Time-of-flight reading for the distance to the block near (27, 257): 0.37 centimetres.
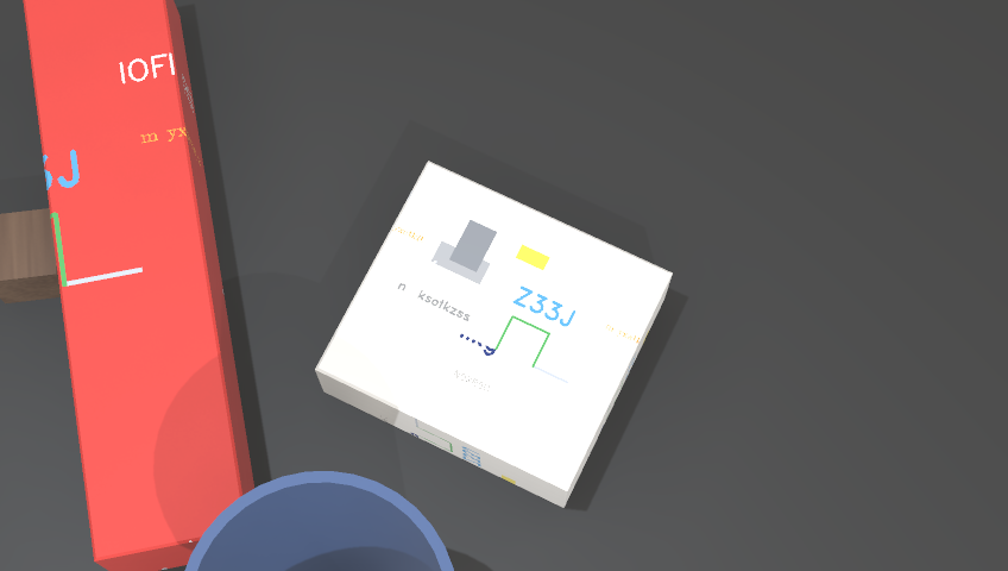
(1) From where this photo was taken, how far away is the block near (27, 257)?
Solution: Roughly 51.8 centimetres. The 0.37 centimetres figure must have the wrong number or unit.
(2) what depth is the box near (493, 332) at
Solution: approx. 50.4 centimetres
